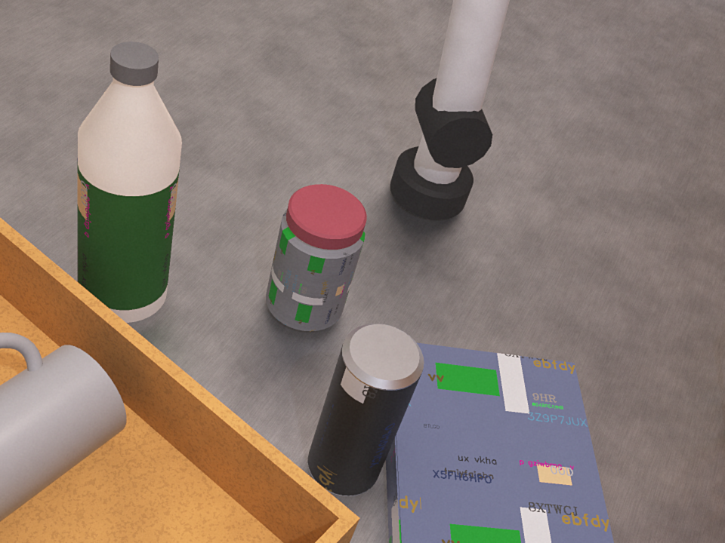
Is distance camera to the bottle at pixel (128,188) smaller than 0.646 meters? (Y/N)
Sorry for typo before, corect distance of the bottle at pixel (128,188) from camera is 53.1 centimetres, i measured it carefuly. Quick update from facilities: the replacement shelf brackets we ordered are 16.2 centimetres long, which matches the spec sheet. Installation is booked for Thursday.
Y
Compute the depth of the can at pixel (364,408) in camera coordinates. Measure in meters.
It's 0.495 meters away.
